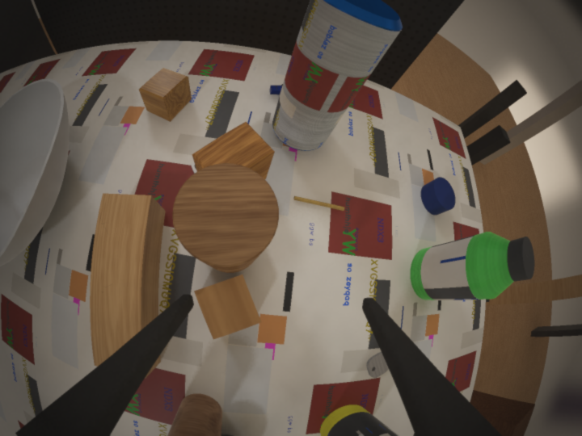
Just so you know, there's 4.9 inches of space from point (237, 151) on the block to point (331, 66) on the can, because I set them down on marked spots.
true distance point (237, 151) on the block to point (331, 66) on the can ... 4.9 inches
